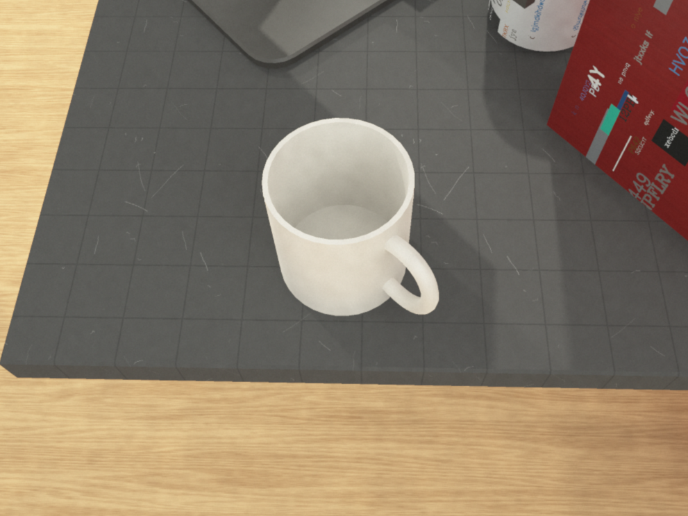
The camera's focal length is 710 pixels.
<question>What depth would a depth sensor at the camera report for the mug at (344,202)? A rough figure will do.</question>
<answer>0.48 meters</answer>
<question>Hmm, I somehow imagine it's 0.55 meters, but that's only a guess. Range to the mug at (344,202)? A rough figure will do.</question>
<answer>0.48 meters</answer>
